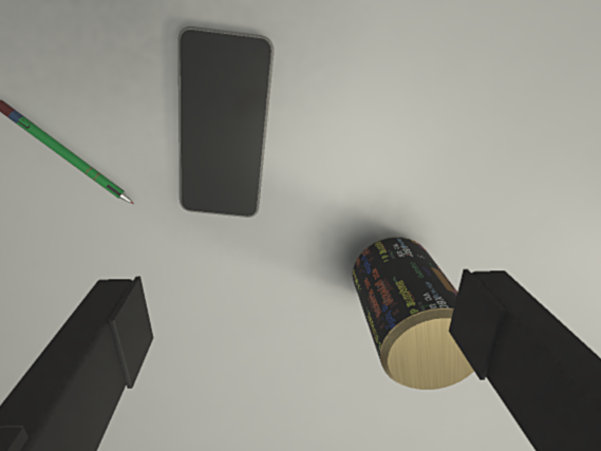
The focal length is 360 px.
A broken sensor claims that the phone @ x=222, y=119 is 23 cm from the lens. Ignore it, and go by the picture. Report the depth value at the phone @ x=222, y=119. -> 27 cm, roughly.
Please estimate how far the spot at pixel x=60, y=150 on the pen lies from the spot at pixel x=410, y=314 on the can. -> It comes to 29 cm.
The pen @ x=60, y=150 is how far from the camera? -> Roughly 27 cm from the viewpoint.
